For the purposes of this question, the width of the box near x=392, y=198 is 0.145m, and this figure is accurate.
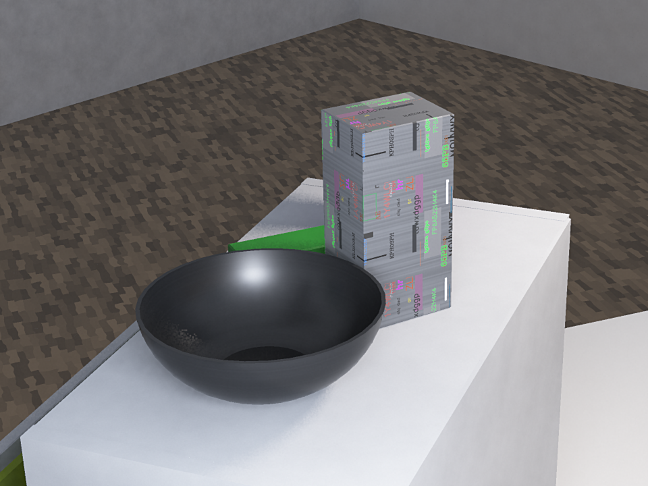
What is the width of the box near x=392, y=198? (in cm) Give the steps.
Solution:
Physical size = 14.5 cm (given)
No estimate is needed, so the answer is 14.5 cm.
